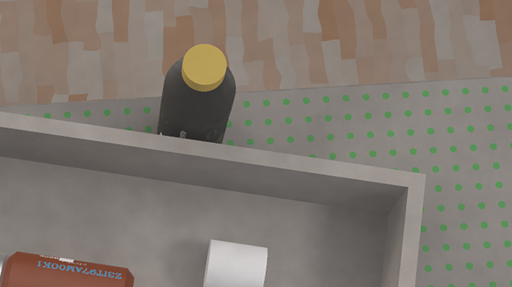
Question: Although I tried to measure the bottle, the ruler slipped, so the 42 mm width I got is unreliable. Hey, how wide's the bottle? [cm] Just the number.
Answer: 5

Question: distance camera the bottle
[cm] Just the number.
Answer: 103.1

